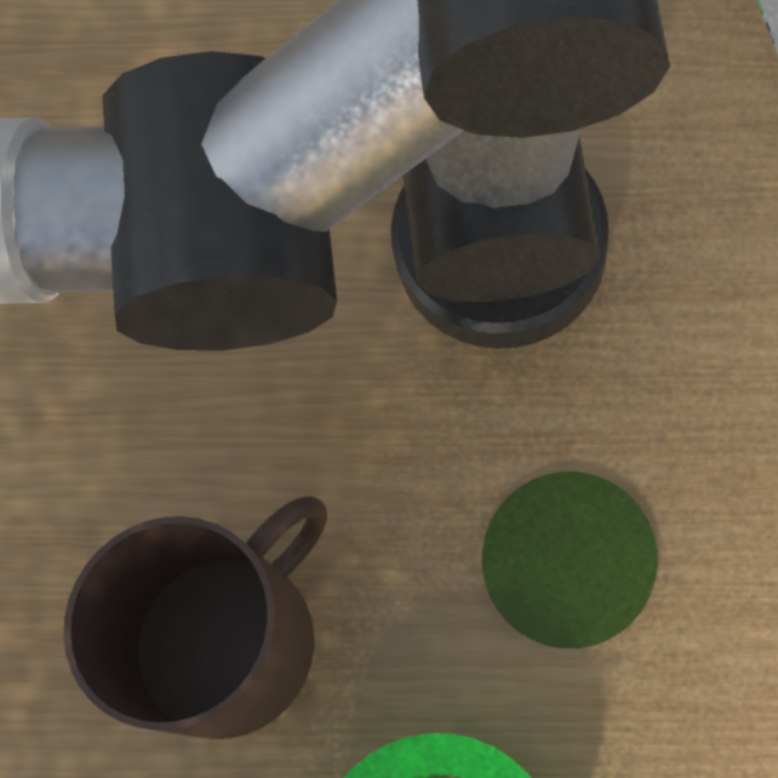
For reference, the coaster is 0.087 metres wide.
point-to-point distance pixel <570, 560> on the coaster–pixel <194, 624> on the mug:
0.188 metres
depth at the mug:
0.711 metres
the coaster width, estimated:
0.087 metres
